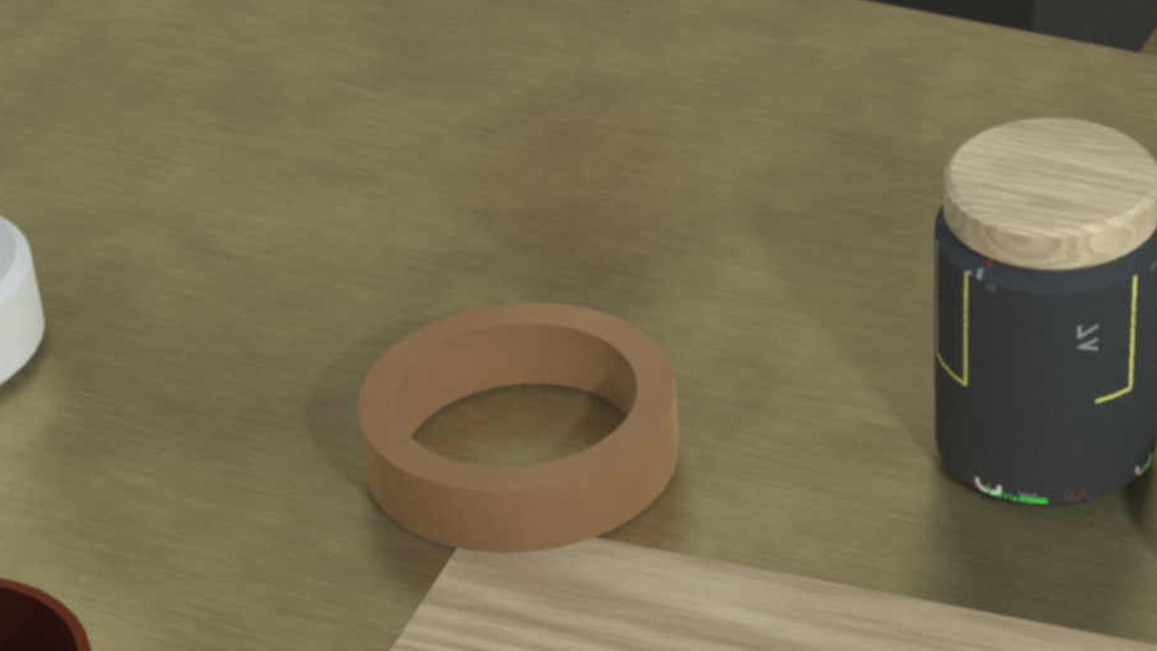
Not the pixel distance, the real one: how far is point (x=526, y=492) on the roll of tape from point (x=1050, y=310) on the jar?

Close to 6.6 inches.

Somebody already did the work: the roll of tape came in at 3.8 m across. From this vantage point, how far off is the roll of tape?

Looks like 37.5 inches.

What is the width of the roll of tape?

That 3.8 m doesn't fit this picture. I'd estimate 3.8 inches.

